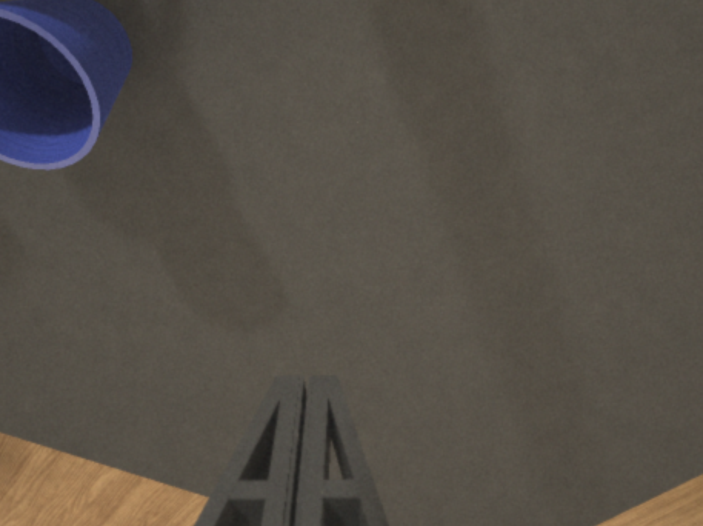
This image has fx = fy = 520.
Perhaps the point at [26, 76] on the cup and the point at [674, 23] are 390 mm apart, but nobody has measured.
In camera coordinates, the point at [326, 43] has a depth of 289 mm.
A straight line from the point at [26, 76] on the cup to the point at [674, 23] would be 341 mm long.
